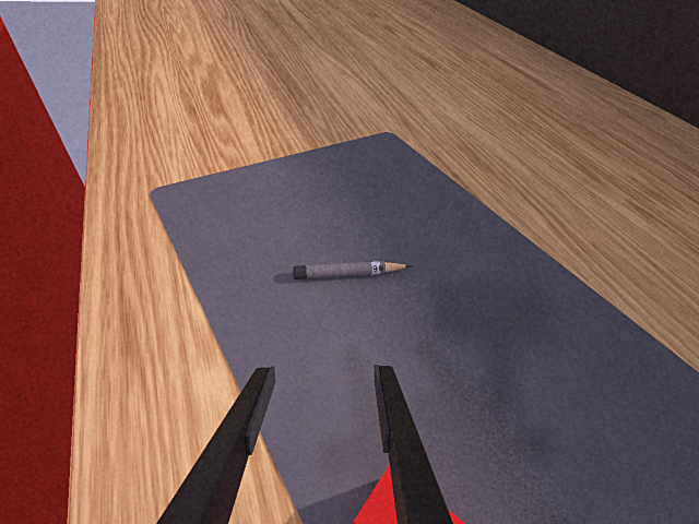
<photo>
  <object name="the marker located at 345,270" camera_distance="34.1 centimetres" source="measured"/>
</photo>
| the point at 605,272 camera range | 39.1 centimetres |
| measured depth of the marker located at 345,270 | 34.1 centimetres |
